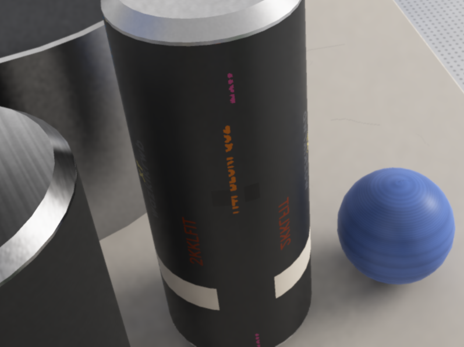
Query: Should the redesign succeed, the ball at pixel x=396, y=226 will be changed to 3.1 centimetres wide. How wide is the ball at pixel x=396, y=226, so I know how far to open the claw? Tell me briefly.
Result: 4.1 centimetres
